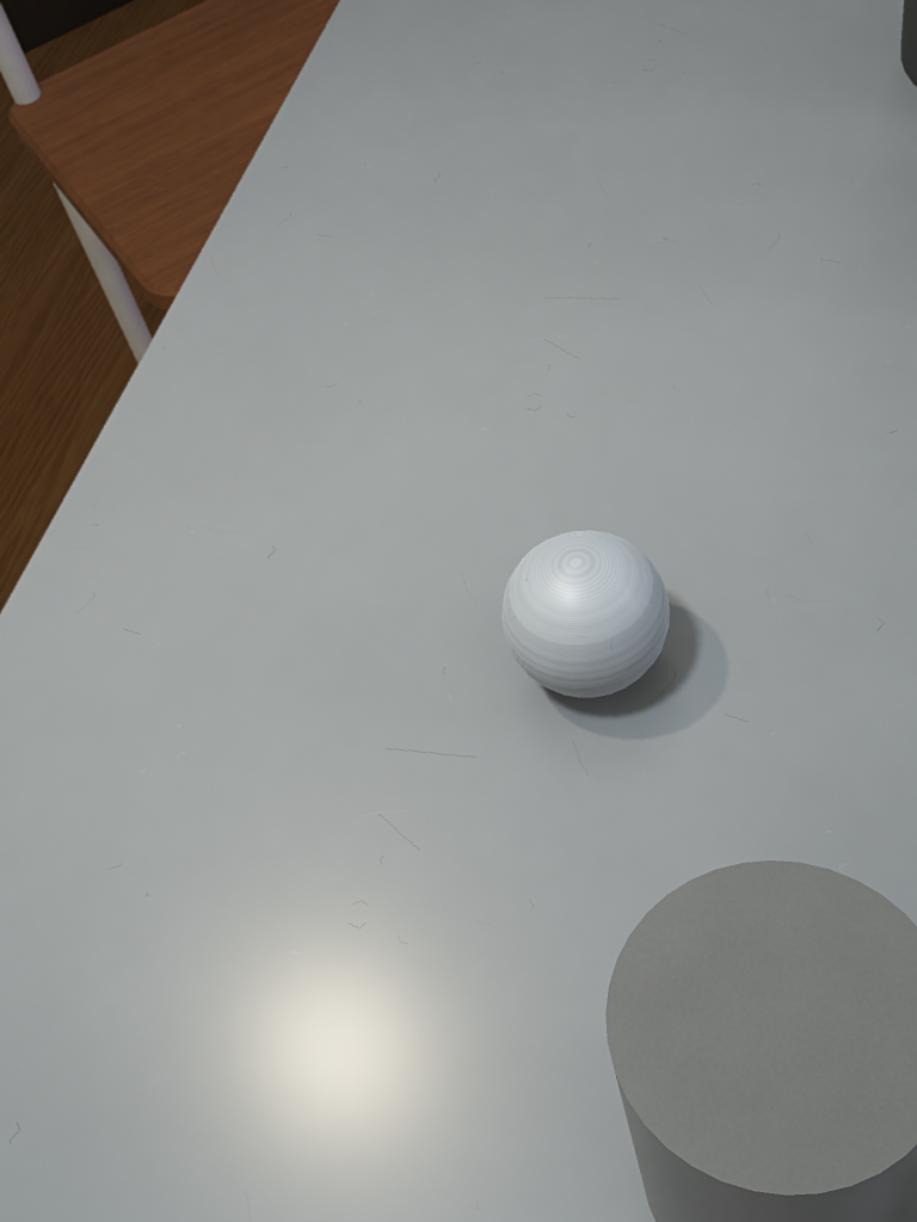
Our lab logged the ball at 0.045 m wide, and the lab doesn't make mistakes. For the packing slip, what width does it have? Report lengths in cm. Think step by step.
Actual span = 4.5 cm (from the question)
So the width is 4.5 cm.
